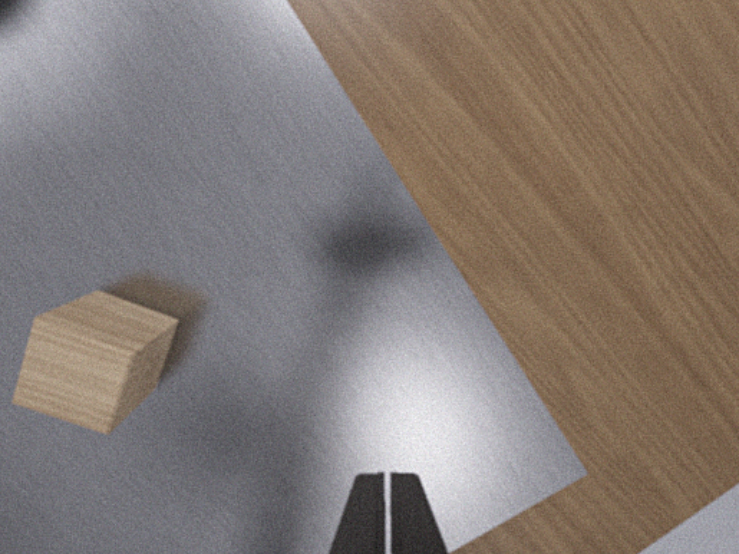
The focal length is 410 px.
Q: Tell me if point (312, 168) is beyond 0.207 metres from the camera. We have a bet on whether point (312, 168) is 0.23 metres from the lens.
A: No.
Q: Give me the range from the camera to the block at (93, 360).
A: The z-distance from the camera to the block at (93, 360) is 0.161 metres.
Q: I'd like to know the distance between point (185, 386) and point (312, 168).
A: Going straight from point (185, 386) to point (312, 168) covers 0.121 metres.
